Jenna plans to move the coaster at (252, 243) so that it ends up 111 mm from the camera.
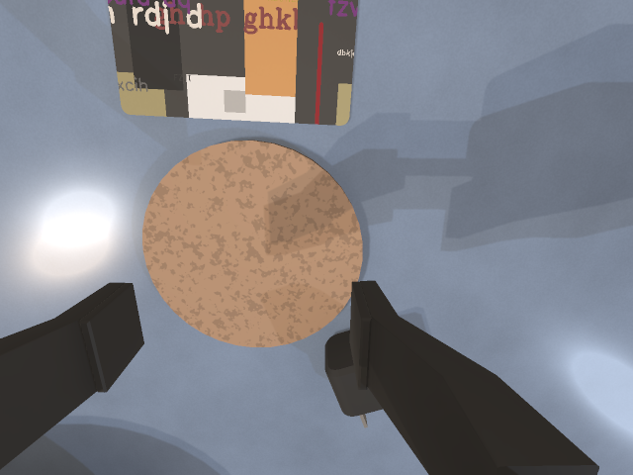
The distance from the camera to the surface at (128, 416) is 173 mm.
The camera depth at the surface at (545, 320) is 152 mm.
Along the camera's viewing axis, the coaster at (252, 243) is 138 mm out.
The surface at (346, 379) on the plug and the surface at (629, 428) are 161 mm apart.
